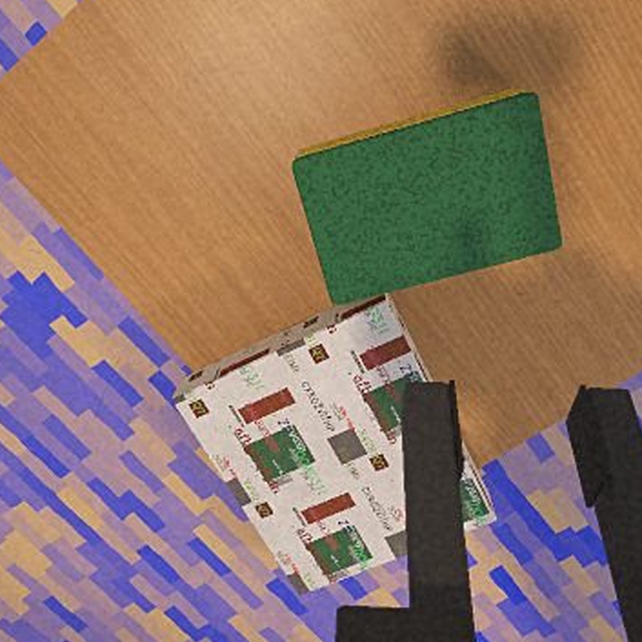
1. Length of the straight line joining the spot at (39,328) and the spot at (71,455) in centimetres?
7.9 cm
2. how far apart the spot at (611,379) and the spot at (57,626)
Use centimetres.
37.3 cm
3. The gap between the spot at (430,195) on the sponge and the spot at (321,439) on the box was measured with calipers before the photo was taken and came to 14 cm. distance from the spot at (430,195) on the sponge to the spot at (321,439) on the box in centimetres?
14 cm
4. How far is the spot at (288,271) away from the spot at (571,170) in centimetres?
15 cm
